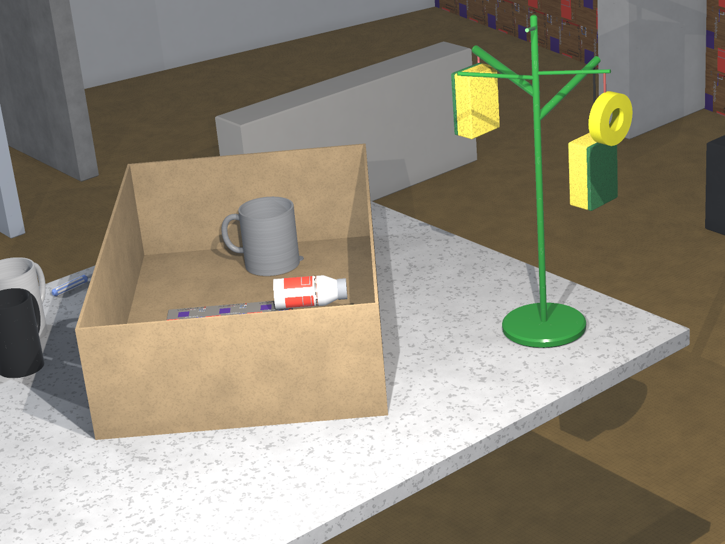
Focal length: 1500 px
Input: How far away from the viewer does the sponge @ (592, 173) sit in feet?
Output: 7 feet
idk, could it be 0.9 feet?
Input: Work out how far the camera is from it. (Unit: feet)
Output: 7 feet
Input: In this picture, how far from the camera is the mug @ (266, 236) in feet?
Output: 8 feet
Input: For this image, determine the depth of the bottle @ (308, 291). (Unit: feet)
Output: 7 feet
